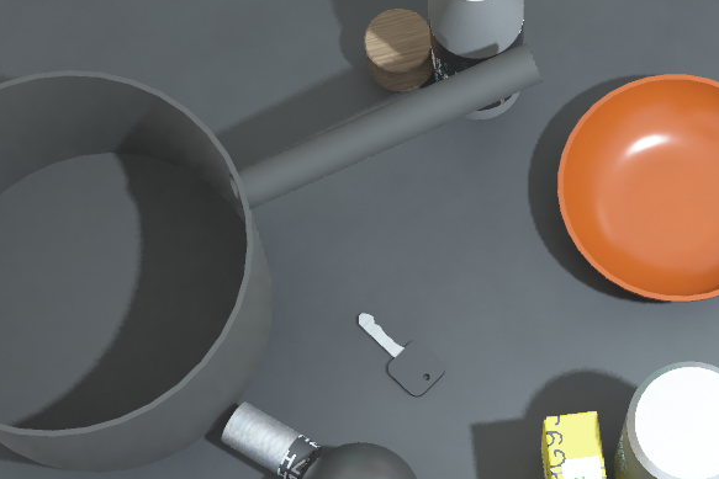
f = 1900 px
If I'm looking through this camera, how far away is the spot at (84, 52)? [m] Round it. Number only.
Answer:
1.16
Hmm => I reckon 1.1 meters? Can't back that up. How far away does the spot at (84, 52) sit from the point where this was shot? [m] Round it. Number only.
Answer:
1.16
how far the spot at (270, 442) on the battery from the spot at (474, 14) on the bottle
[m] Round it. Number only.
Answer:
0.26
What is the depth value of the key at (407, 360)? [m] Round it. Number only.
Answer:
1.09
